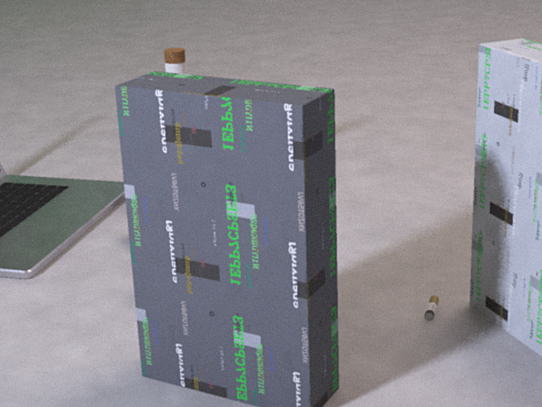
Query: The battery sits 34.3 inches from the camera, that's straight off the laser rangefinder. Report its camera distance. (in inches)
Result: 34.3
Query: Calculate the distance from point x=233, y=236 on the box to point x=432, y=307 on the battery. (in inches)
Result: 9.6
